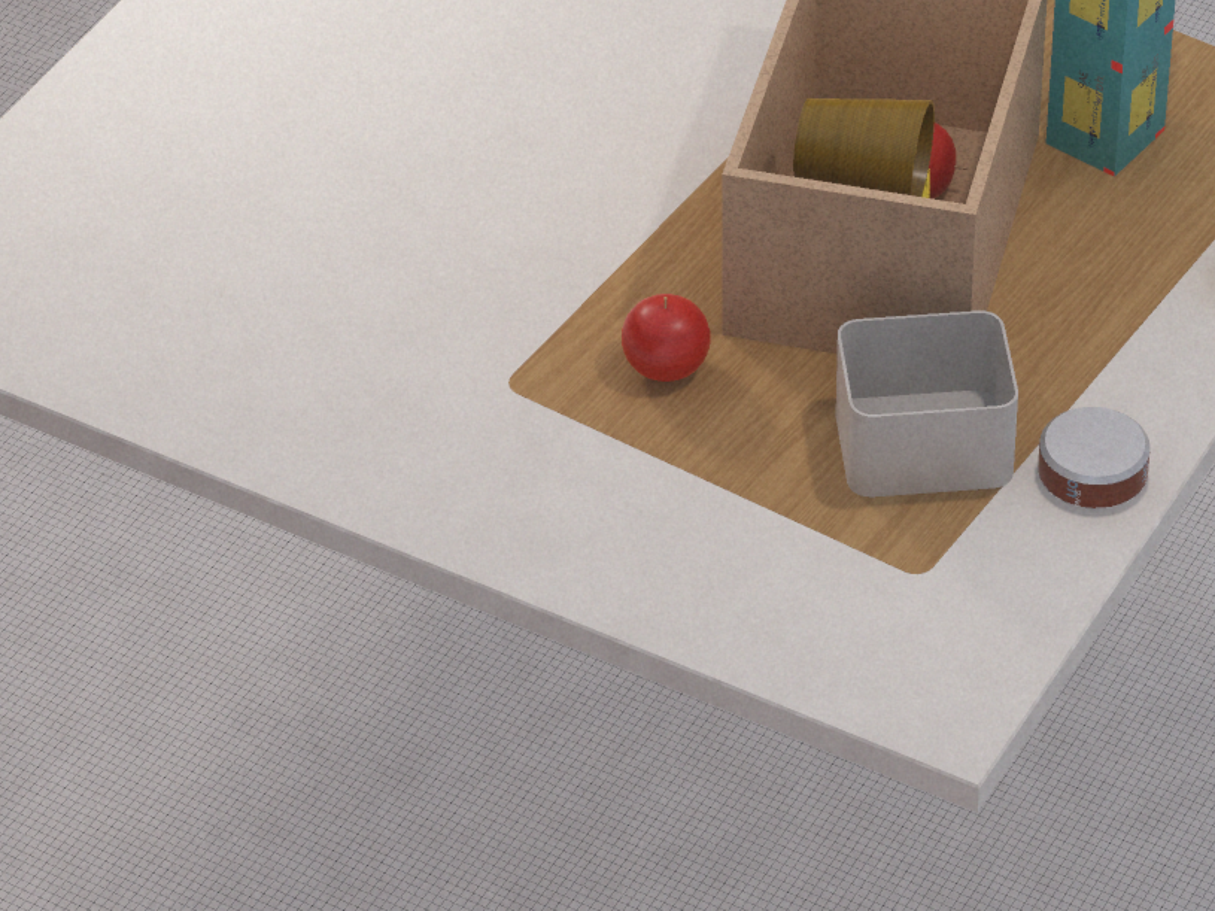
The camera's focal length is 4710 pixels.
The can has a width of 0.08 m.
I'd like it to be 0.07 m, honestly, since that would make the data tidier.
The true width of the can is 0.08 m.
